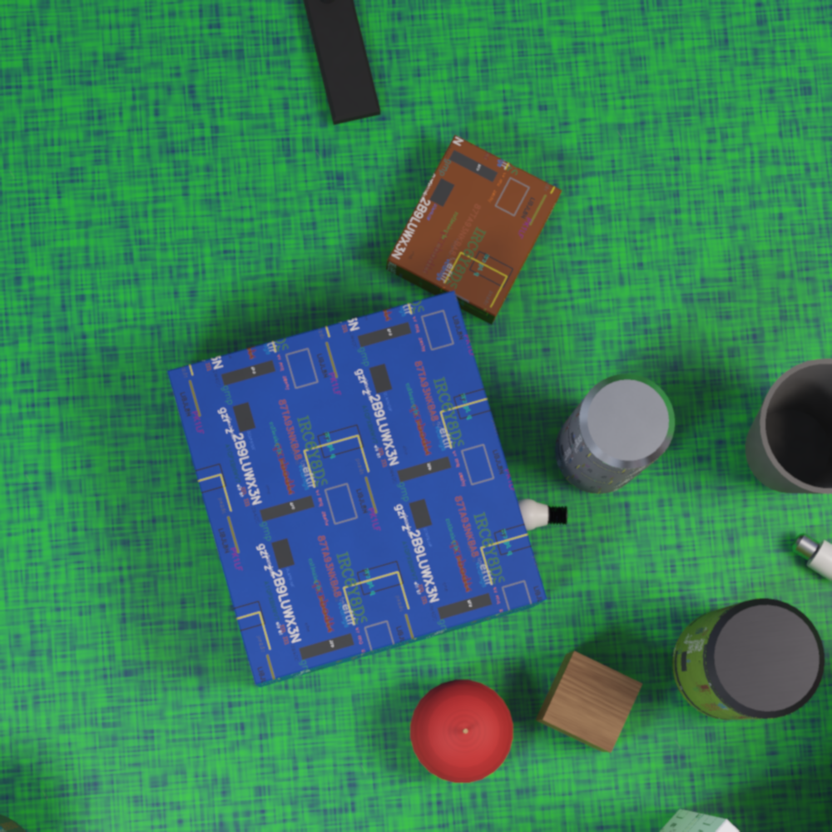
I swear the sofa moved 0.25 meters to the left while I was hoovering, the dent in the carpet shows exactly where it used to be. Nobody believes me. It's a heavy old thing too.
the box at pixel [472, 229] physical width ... 0.074 meters
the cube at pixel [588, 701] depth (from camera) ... 1.242 meters
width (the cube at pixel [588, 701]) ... 0.048 meters
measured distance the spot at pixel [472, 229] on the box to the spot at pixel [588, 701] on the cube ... 0.292 meters
